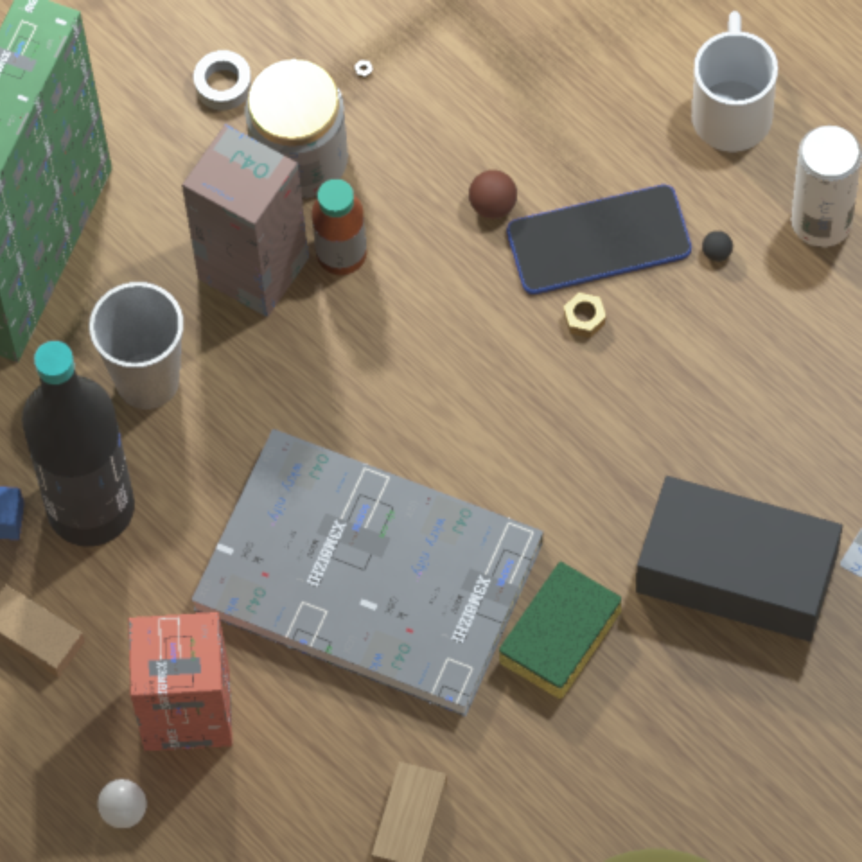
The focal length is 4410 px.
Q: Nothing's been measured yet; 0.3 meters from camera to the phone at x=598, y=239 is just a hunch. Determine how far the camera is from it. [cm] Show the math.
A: True size ≈ 15.0 cm
Edge pixels: (515, 259), (682, 219)
Size in the image = √((682 − 515)² + (259 − 219)²) = 172 px
Depth = focal length × true size ÷ size in the image = 4410 × 15.0 ÷ 172 = 384.6 cm
